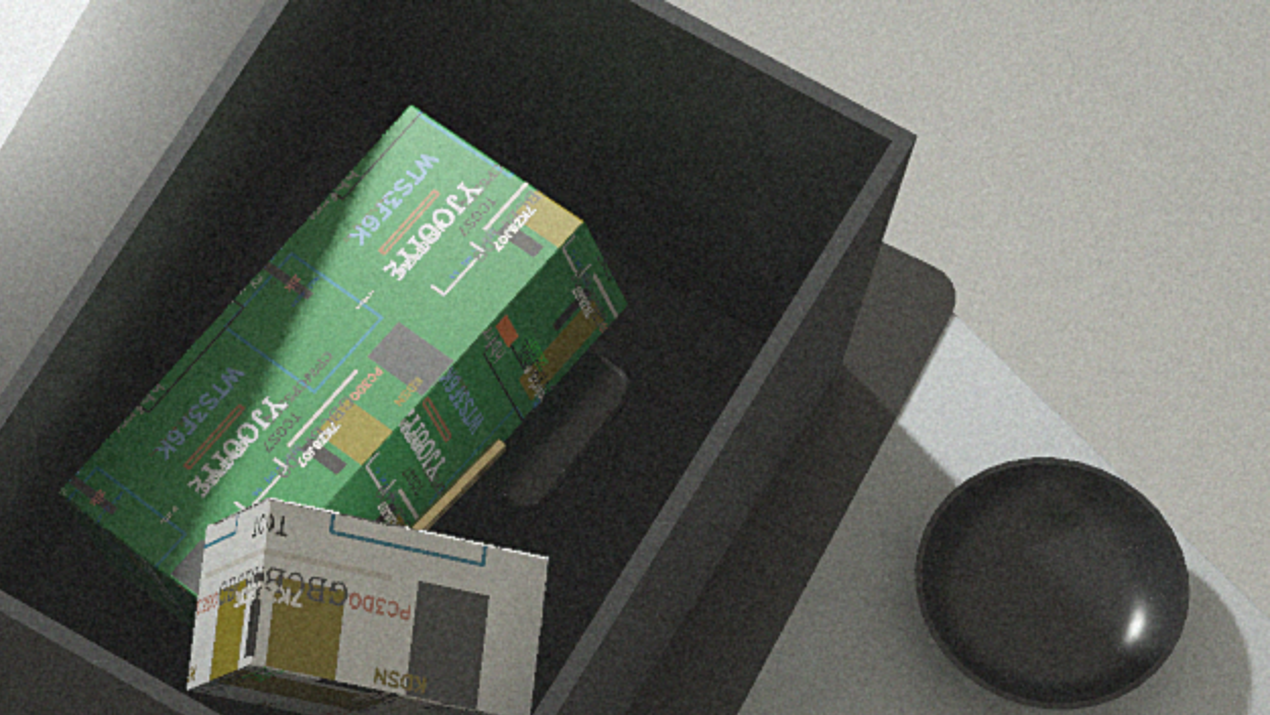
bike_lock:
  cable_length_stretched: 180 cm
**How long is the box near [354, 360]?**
23 cm.

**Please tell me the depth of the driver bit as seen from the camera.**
253 cm, roughly.

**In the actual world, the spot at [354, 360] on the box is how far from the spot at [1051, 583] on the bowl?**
37 cm or so.

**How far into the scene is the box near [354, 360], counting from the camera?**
250 cm.

